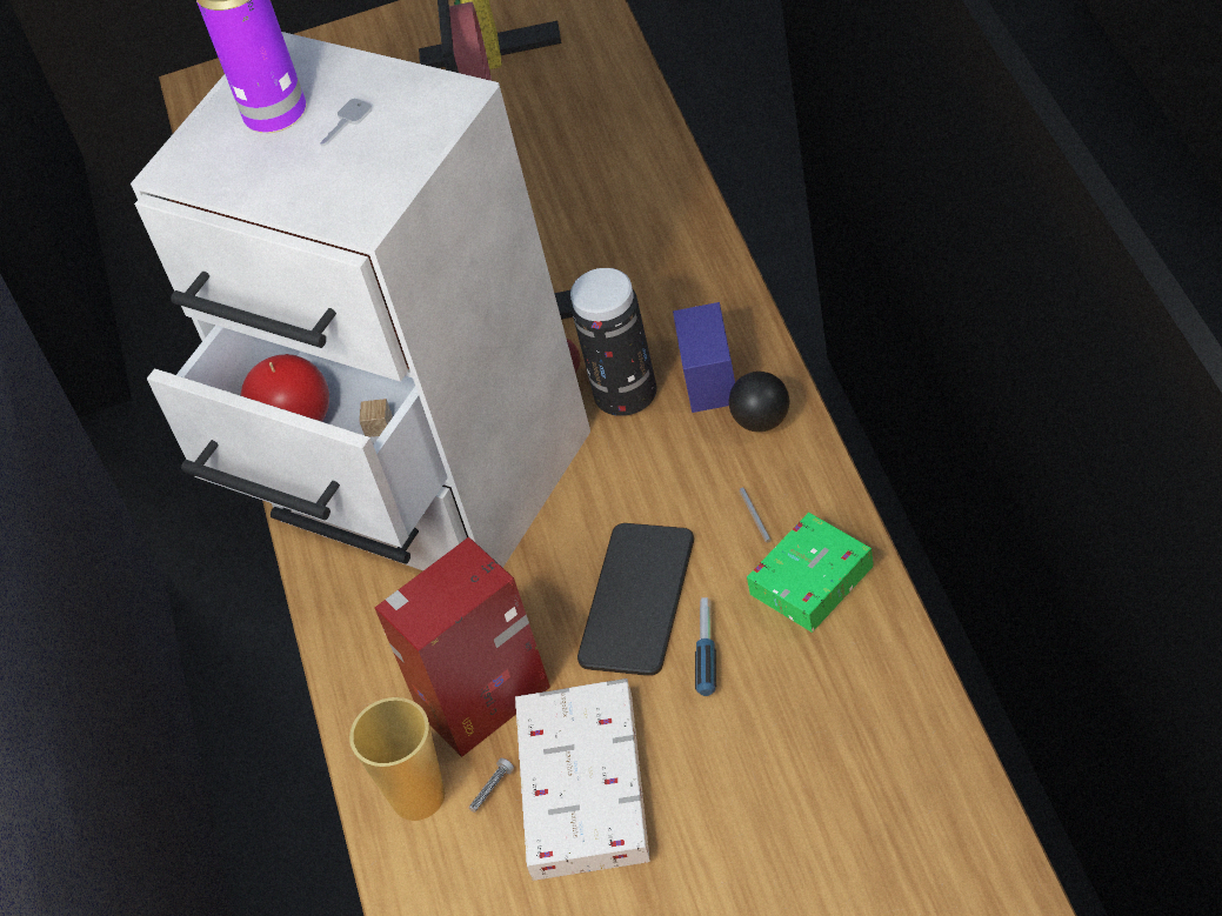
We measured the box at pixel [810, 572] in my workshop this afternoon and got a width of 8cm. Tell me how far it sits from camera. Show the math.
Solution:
True size ≈ 8.0 cm (from the question)
Edges: (774, 610), (844, 534)
Size in the image = sqrt((844 - 774)^2 + (610 - 534)^2) = 103 px
Focal length ≈ 2190 px
Depth = focal length * true size / size in the image = 2190 * 8.0 / 103 = 170.1 cm
